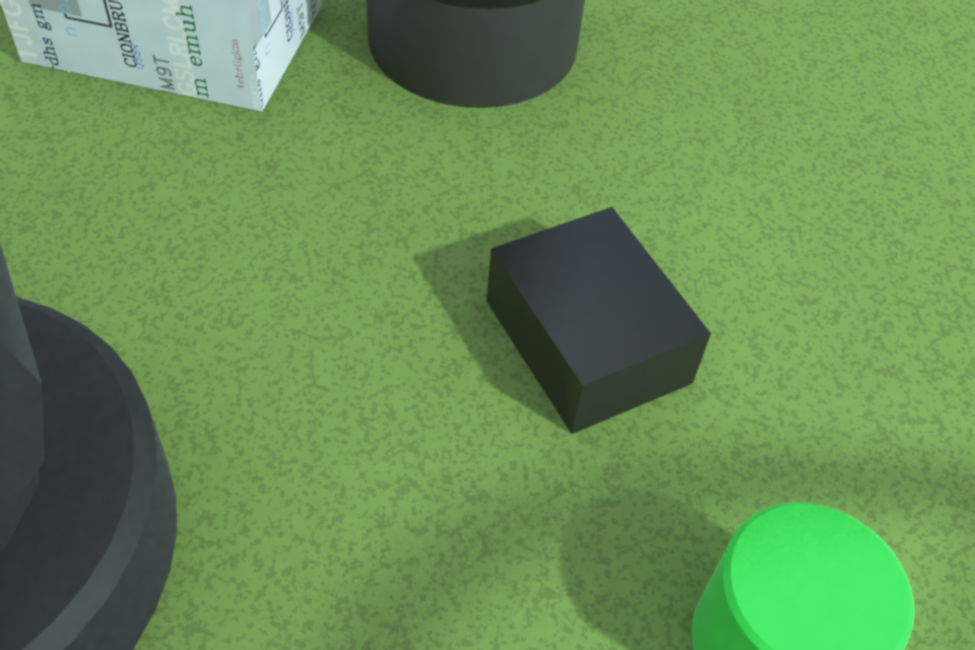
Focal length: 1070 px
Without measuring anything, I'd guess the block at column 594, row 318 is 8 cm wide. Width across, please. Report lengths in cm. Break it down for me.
Depth ~ 29.3 cm
Edges: (524, 359), (662, 270)
Size in pixels = sqrt((662 - 524)**2 + (359 - 270)**2) = 164 px
Physical size = depth * size in pixels / focal length = 29.3 * 164 / 1070 = 4.5 cm
